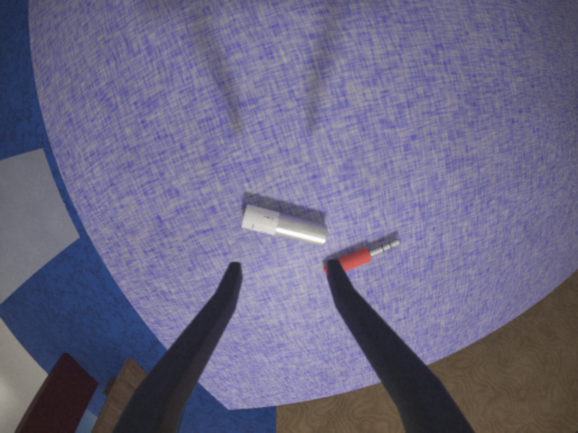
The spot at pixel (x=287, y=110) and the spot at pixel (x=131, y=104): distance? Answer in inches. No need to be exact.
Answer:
Around 5in
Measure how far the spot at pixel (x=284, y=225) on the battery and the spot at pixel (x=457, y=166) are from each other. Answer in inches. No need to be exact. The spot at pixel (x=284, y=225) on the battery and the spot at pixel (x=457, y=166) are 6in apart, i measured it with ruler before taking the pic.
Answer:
6in
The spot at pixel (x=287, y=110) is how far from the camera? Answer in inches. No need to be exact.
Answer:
Around 6in
